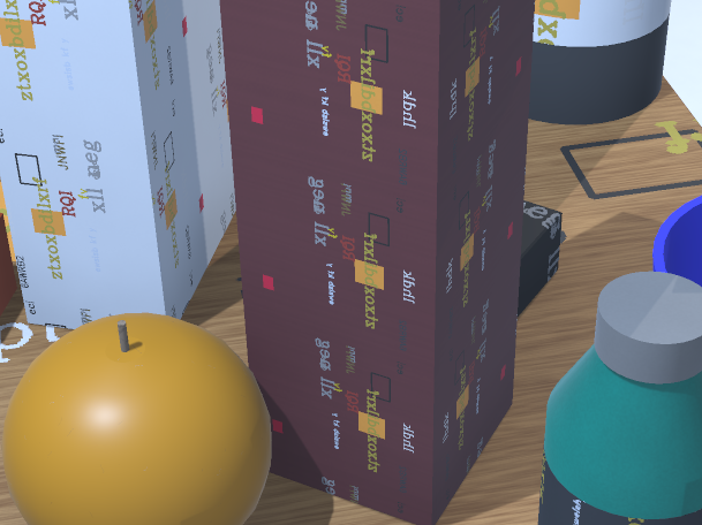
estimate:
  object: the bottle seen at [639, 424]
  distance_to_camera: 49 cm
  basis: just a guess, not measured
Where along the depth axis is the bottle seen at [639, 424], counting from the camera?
about 39.4 cm
